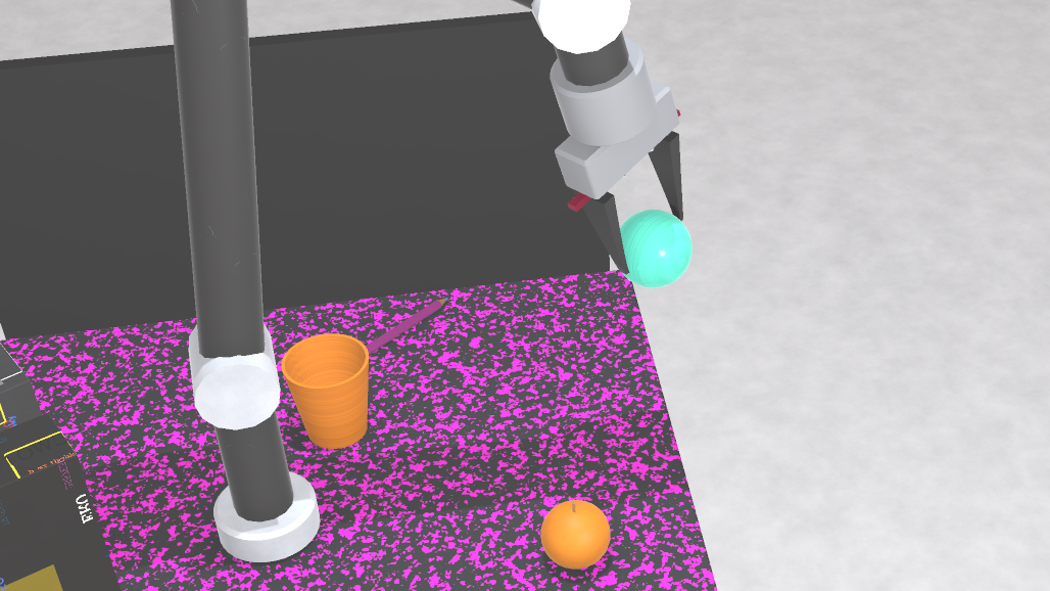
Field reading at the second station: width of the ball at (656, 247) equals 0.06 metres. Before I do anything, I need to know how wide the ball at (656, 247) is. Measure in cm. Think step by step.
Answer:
True size = 6.0 cm (as stated)
No estimate is needed, so the answer is 6.0 cm.
